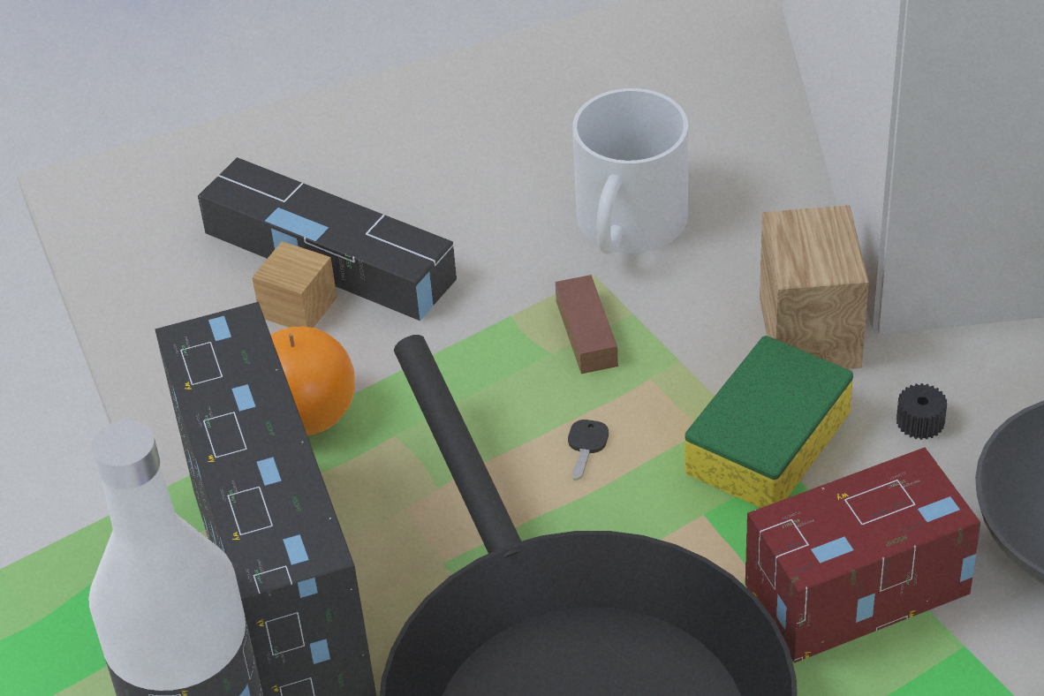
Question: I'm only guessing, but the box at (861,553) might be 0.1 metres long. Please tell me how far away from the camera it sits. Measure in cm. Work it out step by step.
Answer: Real span ≈ 14.1 cm
Edge pixels: (754, 594), (971, 509)
Span in the image = √((971 - 754)² + (594 - 509)²) = 233 px
Focal length ≈ 2270 px
Depth = focal length × real span / span in the image = 2270 × 14.1 / 233 = 137.4 cm
